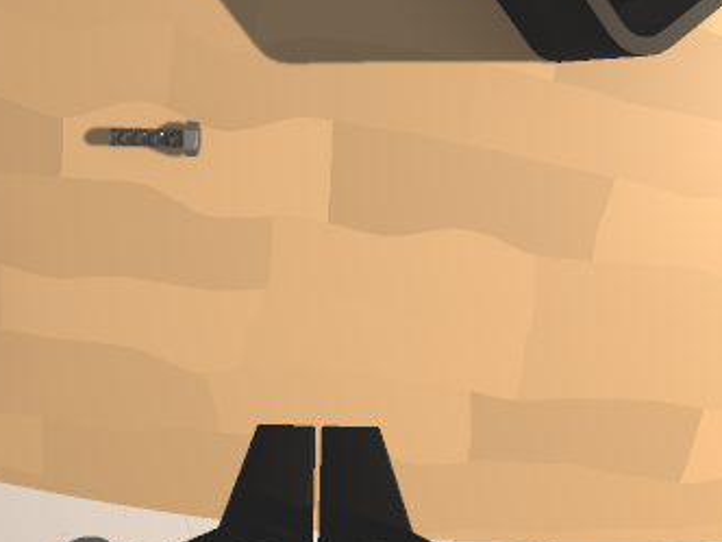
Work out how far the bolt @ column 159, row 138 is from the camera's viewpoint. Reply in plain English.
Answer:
Estimated at 11.8 inches.
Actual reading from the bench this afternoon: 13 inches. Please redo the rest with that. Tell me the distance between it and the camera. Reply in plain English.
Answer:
Depth: 13 inches.
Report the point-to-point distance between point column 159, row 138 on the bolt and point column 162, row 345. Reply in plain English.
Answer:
4 inches
